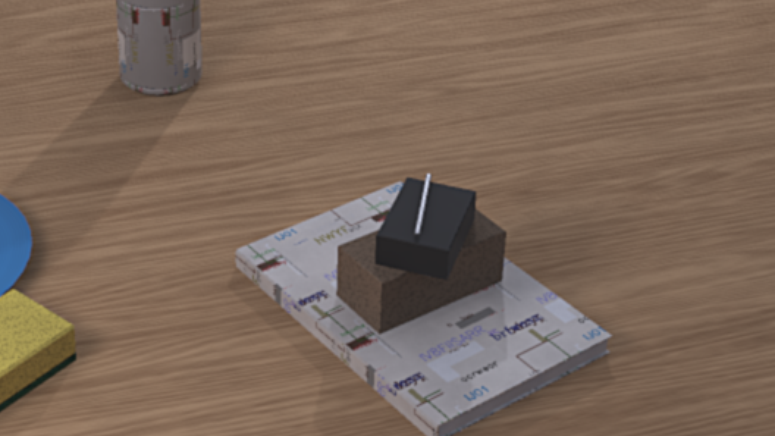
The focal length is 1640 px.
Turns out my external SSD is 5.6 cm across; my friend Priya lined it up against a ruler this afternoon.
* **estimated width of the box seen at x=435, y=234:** 6 cm
